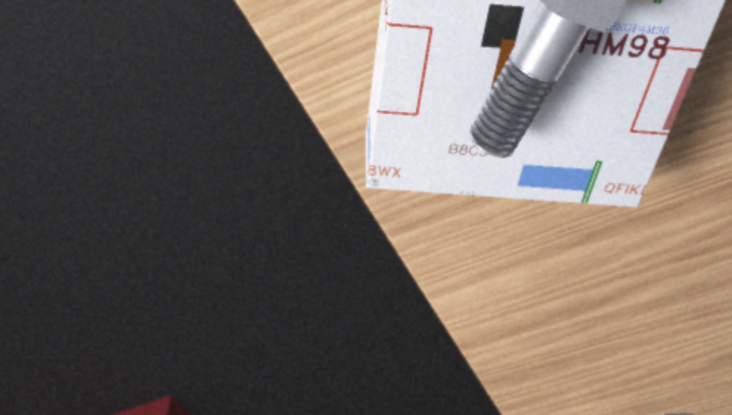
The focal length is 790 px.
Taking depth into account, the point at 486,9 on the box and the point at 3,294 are 131.9 centimeters apart.
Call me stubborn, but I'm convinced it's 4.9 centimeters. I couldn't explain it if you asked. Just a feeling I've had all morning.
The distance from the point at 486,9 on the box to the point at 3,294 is 131.9 centimeters.
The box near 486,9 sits 29.2 centimeters from the camera.
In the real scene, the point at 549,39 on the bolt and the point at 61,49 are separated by 95.9 centimeters, point to point.
